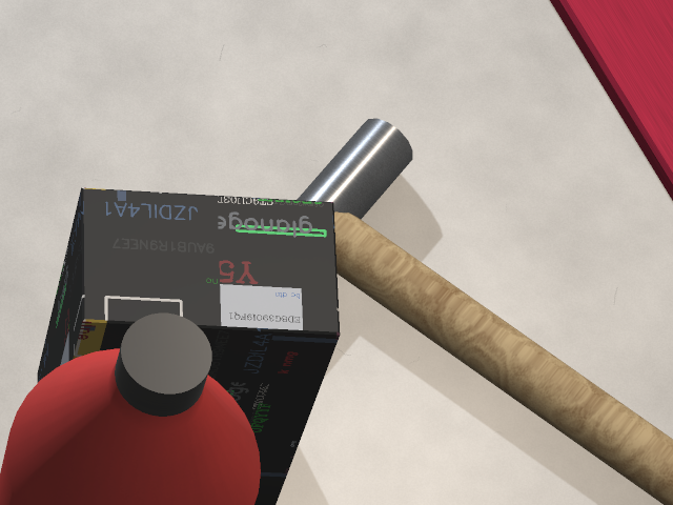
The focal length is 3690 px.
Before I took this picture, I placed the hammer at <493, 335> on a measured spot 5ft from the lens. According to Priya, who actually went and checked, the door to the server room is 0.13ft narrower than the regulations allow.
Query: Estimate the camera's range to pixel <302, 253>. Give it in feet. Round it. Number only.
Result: 5
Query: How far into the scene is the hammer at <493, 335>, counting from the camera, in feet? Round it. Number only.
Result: 5
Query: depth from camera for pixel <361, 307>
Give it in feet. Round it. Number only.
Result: 5
